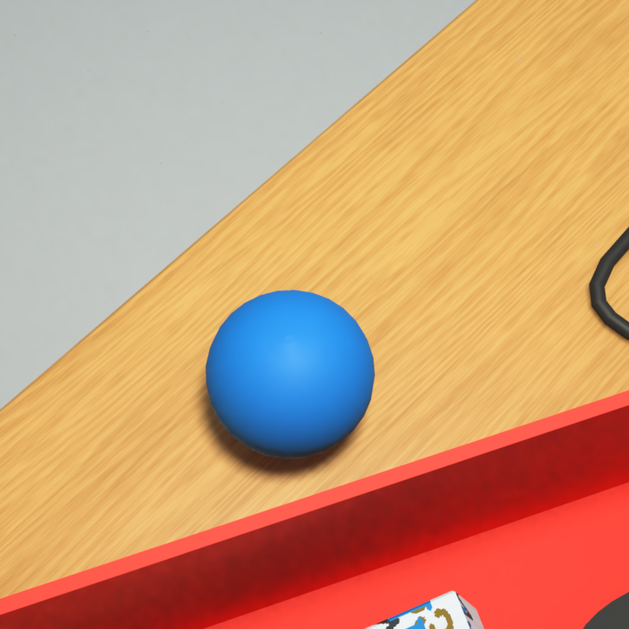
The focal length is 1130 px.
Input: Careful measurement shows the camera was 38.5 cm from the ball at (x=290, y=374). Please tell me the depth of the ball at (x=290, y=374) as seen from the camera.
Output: Depth: 38.5 cm.
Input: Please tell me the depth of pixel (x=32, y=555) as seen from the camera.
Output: The camera is 41.8 cm from pixel (x=32, y=555).
